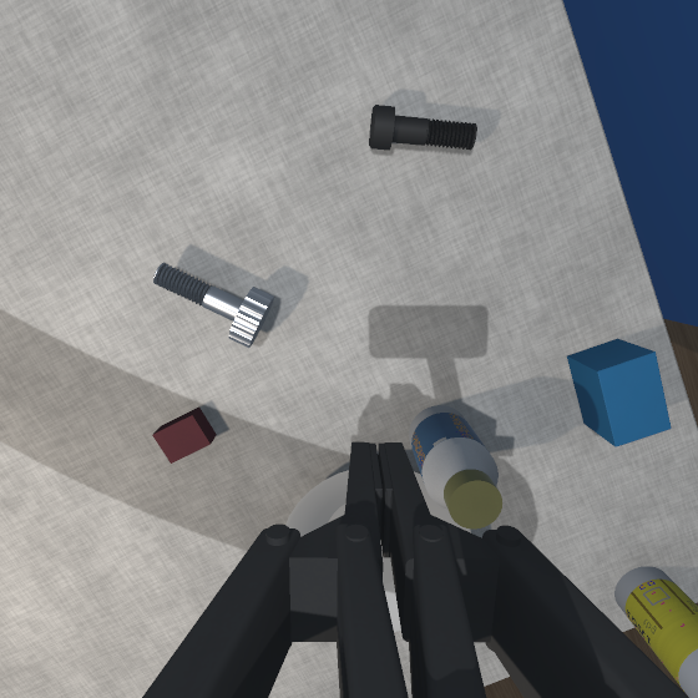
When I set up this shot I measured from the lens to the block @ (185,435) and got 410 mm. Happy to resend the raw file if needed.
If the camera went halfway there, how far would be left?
205 mm
